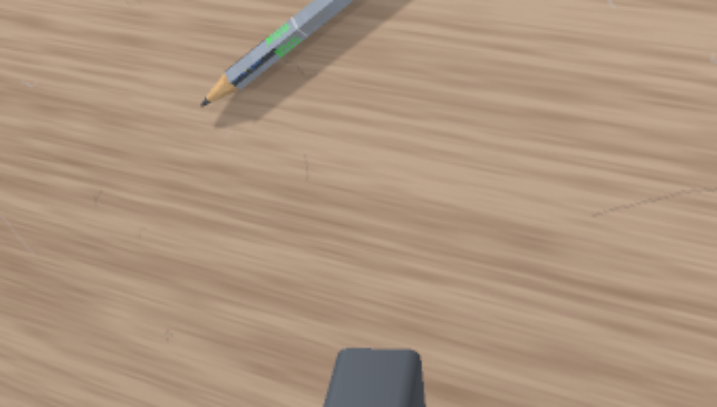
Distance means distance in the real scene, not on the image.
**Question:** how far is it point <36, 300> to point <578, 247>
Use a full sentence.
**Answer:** The Euclidean distance from point <36, 300> to point <578, 247> measures 166 mm.

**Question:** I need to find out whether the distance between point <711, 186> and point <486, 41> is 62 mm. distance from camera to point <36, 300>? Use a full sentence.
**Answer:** The distance from the camera to point <36, 300> is 308 mm.

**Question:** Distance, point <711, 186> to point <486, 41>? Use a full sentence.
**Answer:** The segment joining point <711, 186> and point <486, 41> has a length of 65 mm.

